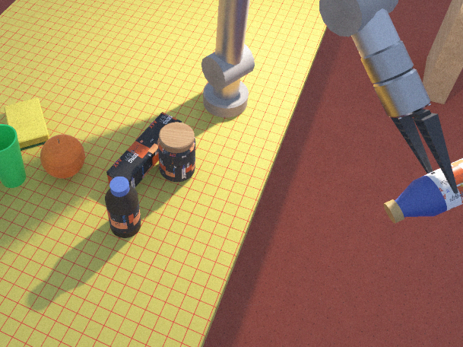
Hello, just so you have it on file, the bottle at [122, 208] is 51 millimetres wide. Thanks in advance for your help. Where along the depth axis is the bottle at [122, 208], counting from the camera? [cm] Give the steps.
Real size = 5.1 cm (given)
Opposite edges: (106, 209), (138, 205)
Size in the image = √((138 − 106)² + (209 − 205)²) = 32 px
Focal length ≈ 530 px
Depth = focal length × real size / size in the image = 530 × 5.1 / 32 = 84.5 cm
